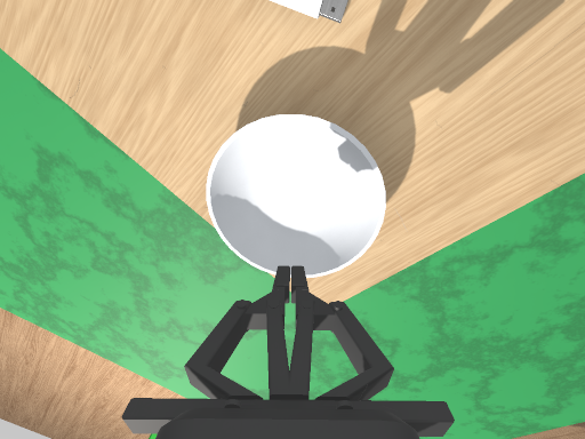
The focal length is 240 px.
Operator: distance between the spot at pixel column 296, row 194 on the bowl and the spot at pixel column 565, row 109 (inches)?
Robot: 6.4 inches
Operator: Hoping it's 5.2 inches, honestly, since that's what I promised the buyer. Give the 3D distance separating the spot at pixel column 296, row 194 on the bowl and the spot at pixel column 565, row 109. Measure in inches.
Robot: 6.4 inches
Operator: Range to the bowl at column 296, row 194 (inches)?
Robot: 7 inches
